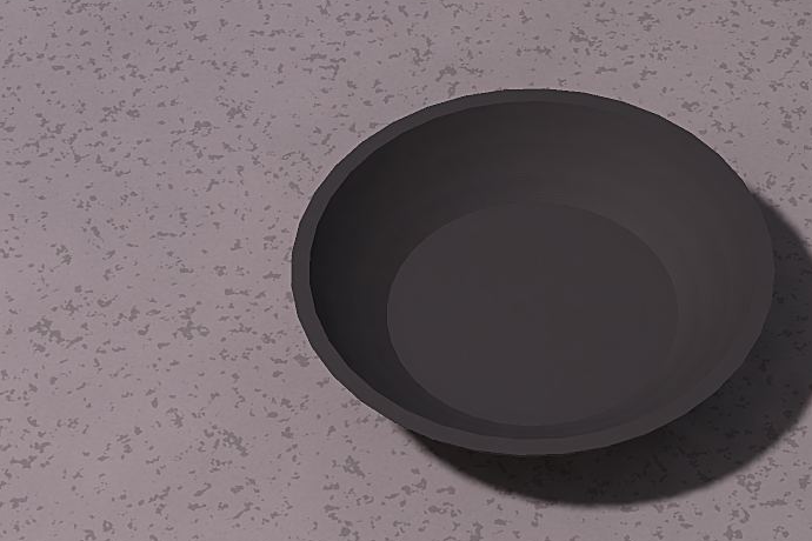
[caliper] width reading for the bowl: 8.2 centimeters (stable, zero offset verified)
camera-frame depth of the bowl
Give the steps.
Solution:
Real size = 8.2 cm, as given
Opposite edges: (291, 281), (773, 264)
Size in pixels = √((773 − 291)² + (281 − 264)²) = 482 px
Focal length ≈ 2870 px
Distance = focal length × real size ÷ size in pixels = 2870 × 8.2 ÷ 482 = 48.8 cm
